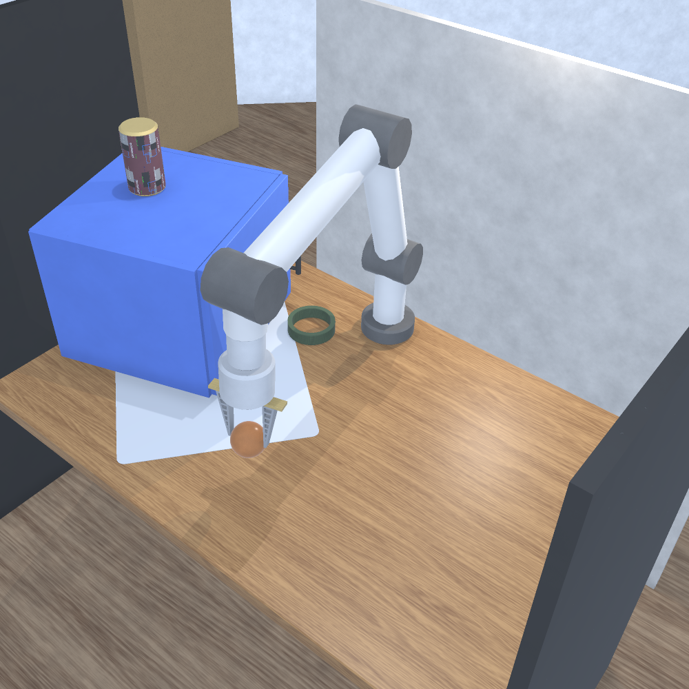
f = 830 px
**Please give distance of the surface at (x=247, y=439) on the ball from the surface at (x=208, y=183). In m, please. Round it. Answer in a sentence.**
As the crow flies, the surface at (x=247, y=439) on the ball to the surface at (x=208, y=183) is 0.5 m.

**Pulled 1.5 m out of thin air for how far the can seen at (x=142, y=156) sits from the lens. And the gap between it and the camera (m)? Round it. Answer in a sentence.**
The can seen at (x=142, y=156) is at a depth of 1.4 m.

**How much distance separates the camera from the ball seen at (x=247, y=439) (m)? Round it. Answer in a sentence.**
The ball seen at (x=247, y=439) sits 1.2 m from the camera.

